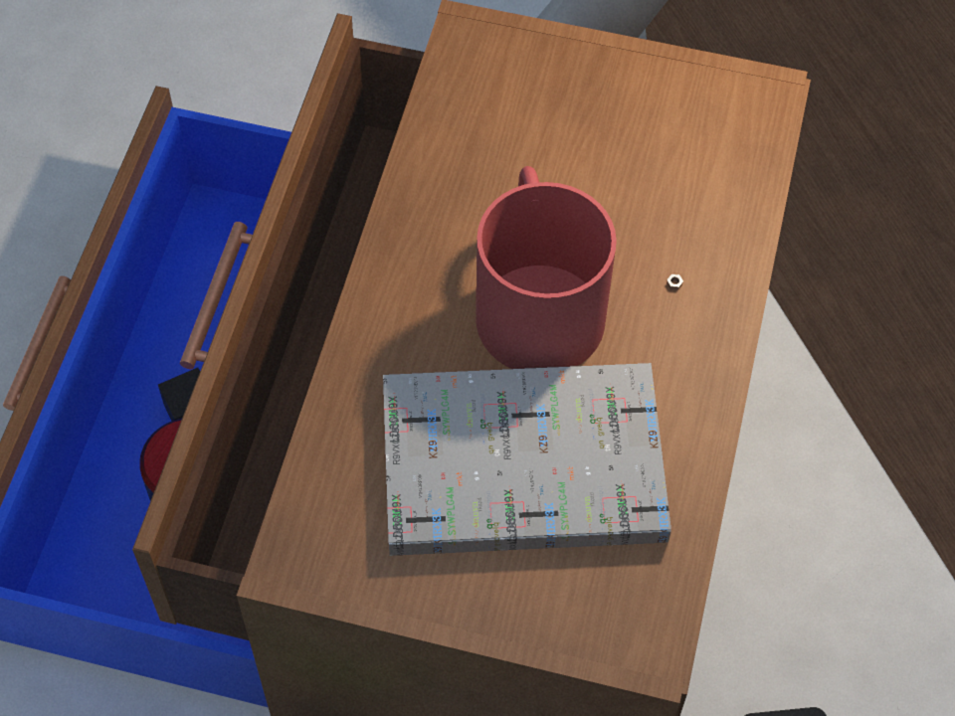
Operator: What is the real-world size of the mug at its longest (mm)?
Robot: 123
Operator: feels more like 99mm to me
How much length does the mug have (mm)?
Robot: 123
